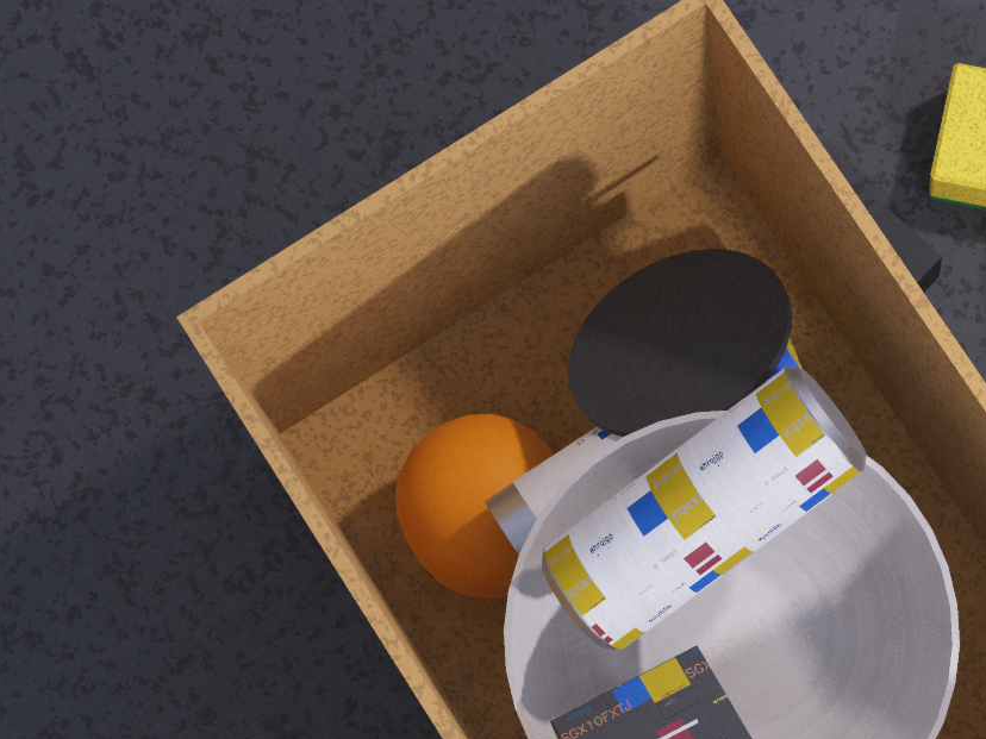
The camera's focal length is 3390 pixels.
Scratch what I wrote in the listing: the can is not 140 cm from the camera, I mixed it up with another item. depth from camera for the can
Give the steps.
Physical span: about 5.2 cm
Edges: (663, 458), (740, 561)
Span in pixels = sqrt((740 - 663)^2 + (561 - 458)^2) = 129 px
Depth = focal length * physical span / span in pixels = 3390 * 5.2 / 129 = 136.7 cm
